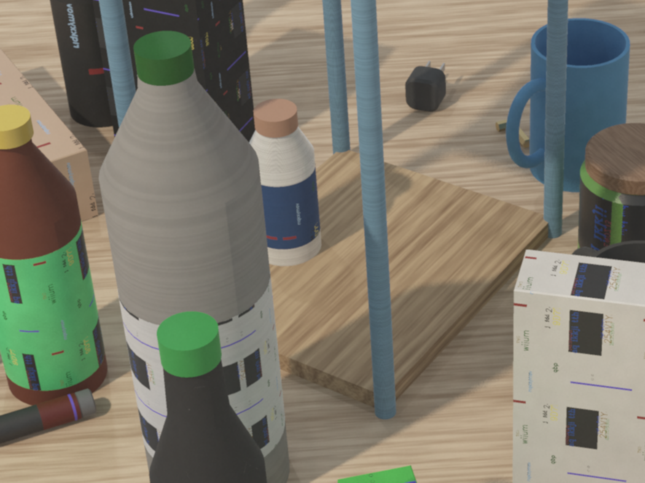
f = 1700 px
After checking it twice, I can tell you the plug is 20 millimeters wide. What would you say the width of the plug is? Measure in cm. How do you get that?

Physical span ≈ 2.0 cm, as given
Answer: 2.0 cm
